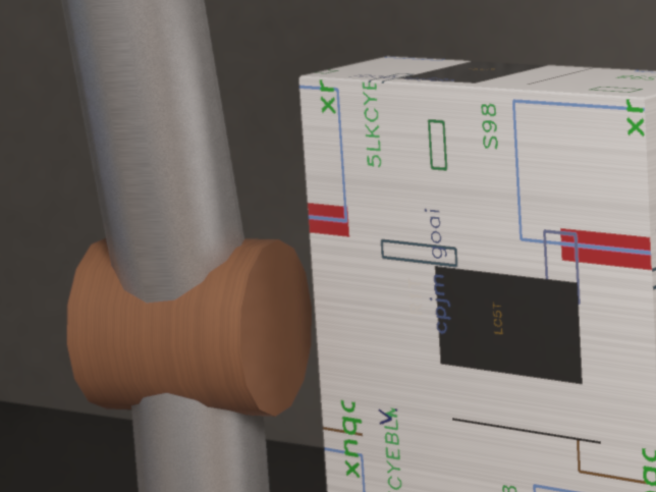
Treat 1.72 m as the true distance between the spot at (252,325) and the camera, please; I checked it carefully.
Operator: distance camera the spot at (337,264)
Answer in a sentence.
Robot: That's 1.71 m.
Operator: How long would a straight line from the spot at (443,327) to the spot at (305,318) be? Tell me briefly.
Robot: 0.15 m
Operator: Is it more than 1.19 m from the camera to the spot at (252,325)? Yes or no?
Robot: yes
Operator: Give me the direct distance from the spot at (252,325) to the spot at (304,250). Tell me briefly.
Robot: 3.67 m
